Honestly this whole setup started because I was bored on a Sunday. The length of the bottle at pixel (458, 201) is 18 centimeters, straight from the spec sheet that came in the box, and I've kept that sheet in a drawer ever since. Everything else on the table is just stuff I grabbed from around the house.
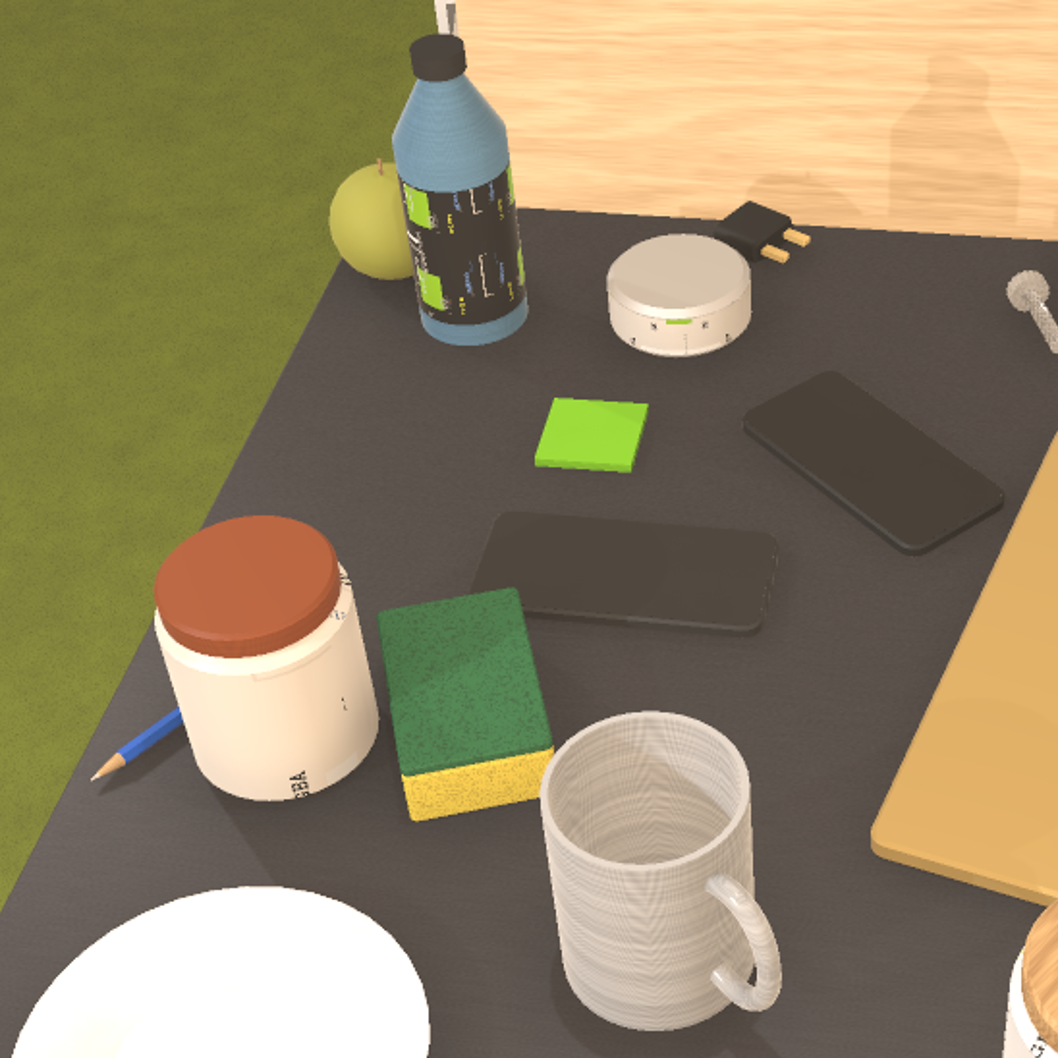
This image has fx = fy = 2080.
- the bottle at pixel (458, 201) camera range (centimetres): 113.9
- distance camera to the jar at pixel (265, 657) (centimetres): 89.3
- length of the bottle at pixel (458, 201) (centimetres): 18
